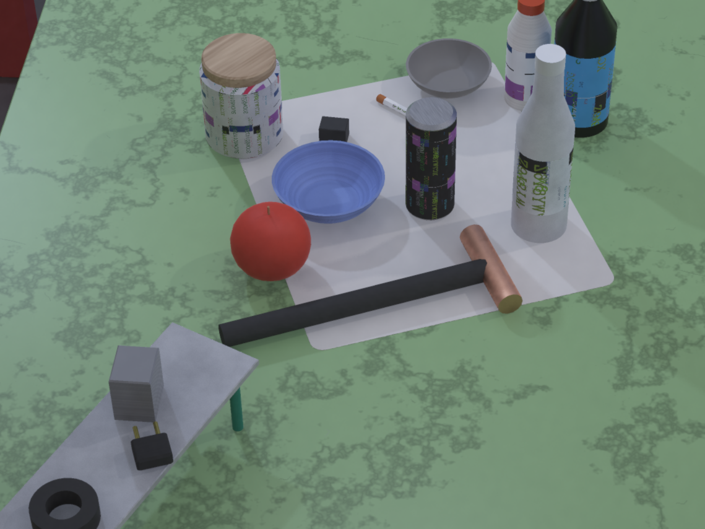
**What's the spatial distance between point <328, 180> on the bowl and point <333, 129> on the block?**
~0.07 m

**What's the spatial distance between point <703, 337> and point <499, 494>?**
~0.29 m

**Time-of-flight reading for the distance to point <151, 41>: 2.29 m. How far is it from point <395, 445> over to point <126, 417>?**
~0.26 m

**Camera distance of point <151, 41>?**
2.29 m

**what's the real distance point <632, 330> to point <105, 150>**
~0.63 m

